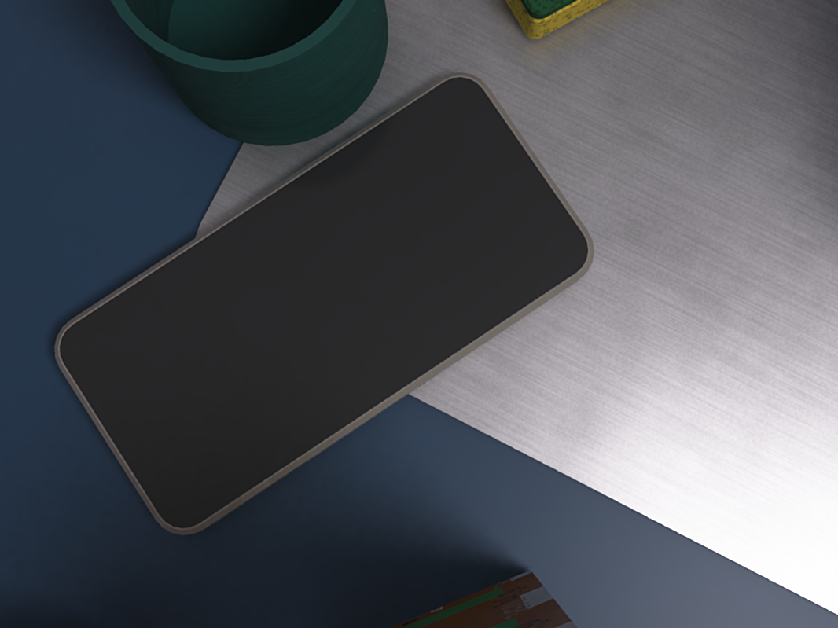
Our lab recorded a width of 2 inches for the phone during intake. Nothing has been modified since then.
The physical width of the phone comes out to 2 inches.
